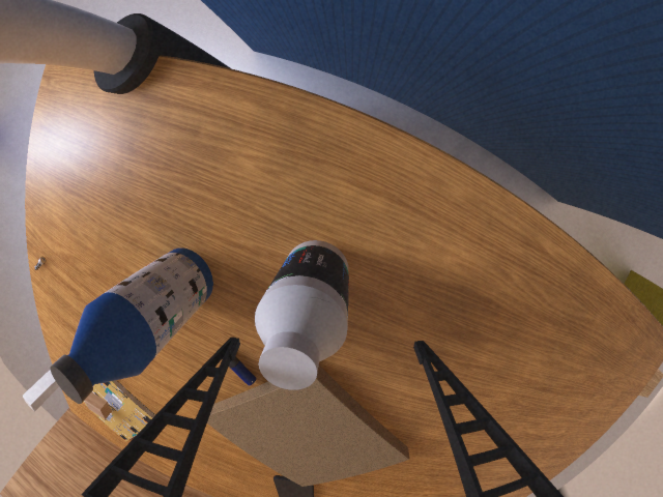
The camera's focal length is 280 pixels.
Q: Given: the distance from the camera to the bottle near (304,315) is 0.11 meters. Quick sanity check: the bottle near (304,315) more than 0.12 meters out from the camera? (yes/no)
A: No
